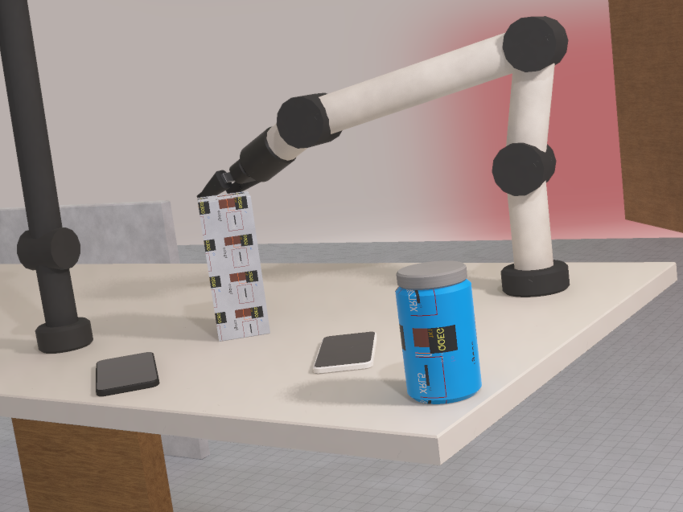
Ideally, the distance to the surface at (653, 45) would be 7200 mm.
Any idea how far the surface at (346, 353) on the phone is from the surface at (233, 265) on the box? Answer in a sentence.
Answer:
That's roughly 245 mm.
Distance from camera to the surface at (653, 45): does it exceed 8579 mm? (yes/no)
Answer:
No
